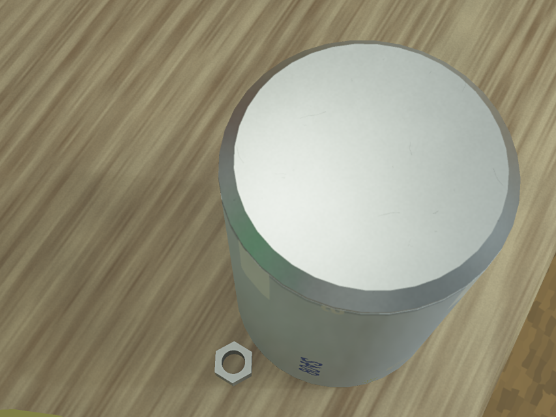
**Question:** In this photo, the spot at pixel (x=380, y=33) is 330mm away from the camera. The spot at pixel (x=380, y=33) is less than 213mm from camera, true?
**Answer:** no

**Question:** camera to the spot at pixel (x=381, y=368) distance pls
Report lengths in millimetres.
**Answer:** ~243mm

